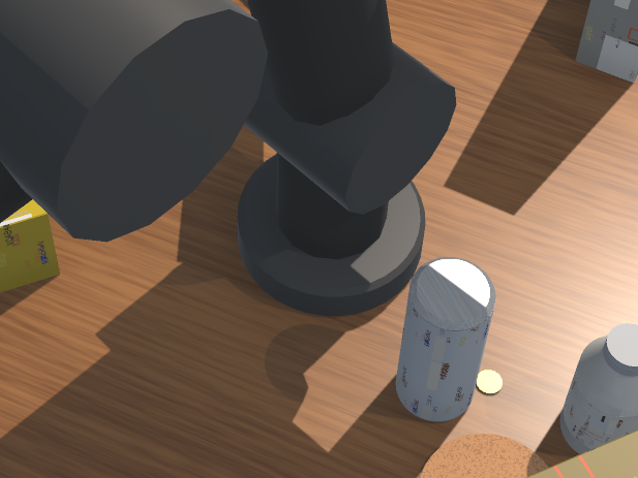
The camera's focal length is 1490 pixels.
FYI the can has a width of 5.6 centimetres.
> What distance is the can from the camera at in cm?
102.4
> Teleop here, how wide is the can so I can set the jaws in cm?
5.6
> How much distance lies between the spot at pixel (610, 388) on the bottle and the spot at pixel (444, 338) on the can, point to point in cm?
12.1
